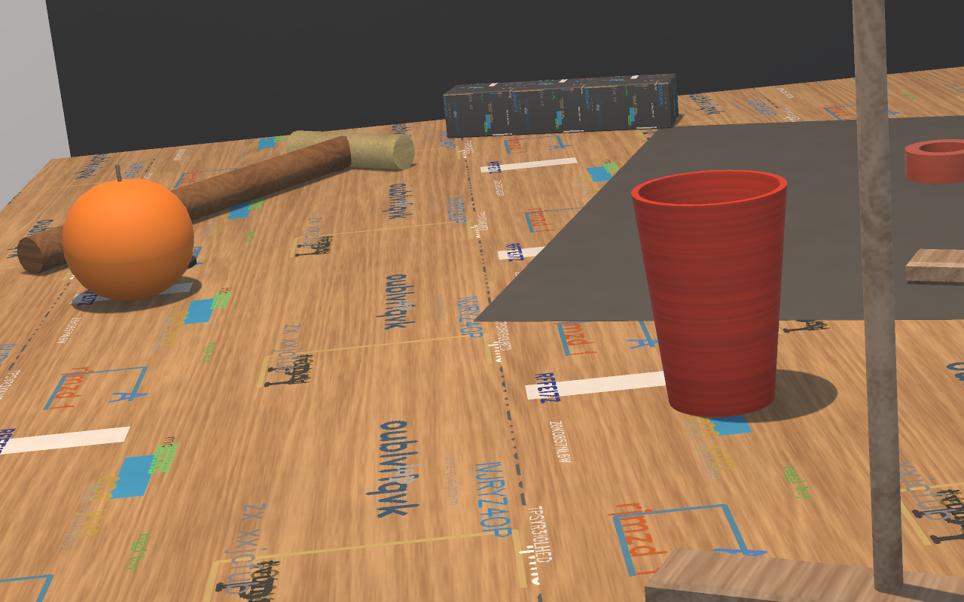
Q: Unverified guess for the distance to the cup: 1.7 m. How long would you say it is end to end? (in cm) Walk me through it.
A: Distance ≈ 79.9 cm
Opposite edges: (709, 171), (709, 416)
Span in the image = 416 - 171 = 245 px
Focal length ≈ 1780 px
Real span = distance * span in the image / focal length = 79.9 * 245 / 1780 = 11.0 cm
